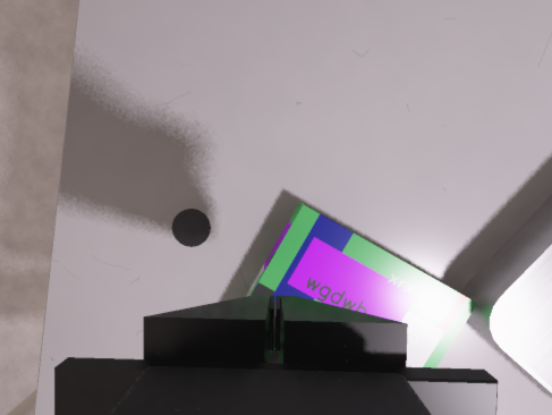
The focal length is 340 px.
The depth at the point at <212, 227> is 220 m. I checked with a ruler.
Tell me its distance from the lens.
It looks closer to 223 mm, so I'd double-check that 220 m.
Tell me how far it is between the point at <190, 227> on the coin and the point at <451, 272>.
approximately 174 mm
